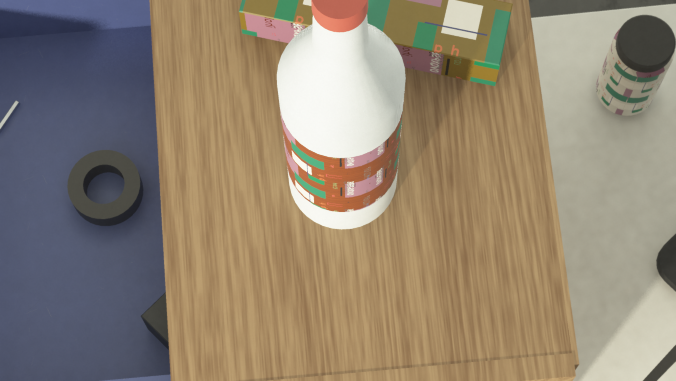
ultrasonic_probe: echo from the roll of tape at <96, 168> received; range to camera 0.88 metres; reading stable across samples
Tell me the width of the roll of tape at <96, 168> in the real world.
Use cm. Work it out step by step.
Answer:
Depth ≈ 88.0 cm (given)
Edge pixels: (72, 204), (138, 171)
Span in the image = √((138 - 72)² + (204 - 171)²) = 74 px
Focal length ≈ 1550 px
Real span = depth × span in the image / focal length = 88.0 × 74 / 1550 = 4.2 cm
